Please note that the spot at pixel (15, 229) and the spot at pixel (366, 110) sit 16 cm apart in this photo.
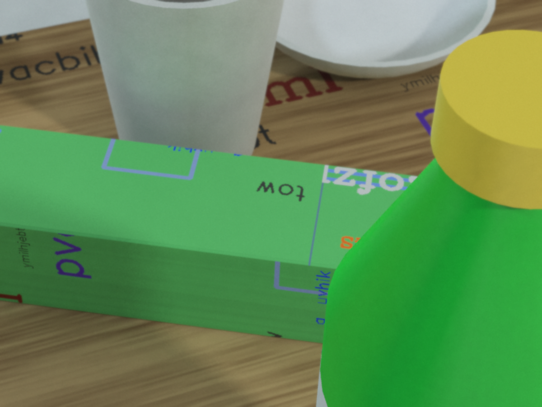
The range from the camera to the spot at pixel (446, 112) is 20 cm.
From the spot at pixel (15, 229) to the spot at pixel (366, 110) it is 16 cm.
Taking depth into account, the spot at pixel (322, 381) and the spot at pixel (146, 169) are 16.8 cm apart.
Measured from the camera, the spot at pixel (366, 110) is 48.8 cm away.
